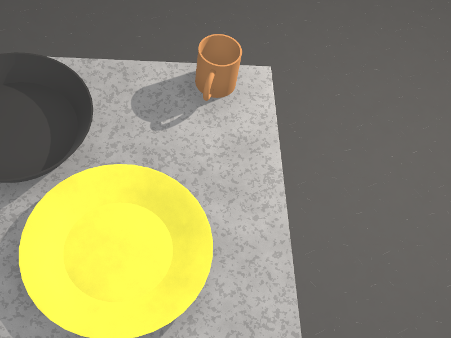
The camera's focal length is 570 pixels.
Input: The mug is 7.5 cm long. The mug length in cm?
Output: 7.5 cm
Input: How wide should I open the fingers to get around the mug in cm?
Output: 4.8 cm
